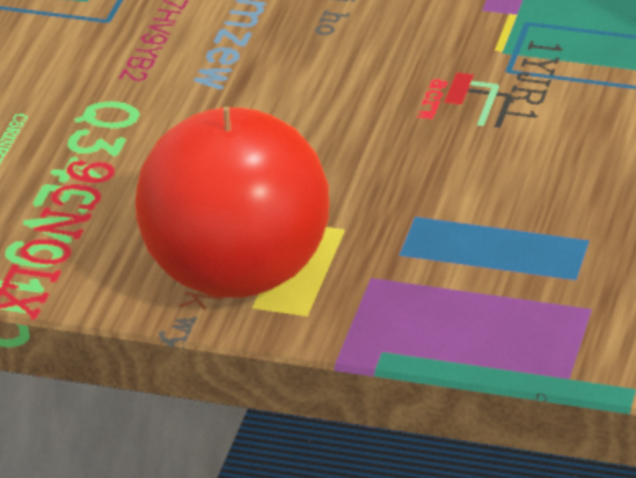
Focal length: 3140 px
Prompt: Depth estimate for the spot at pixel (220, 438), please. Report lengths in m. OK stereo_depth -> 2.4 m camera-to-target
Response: 2.4

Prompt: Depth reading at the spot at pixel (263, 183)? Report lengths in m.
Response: 1.19

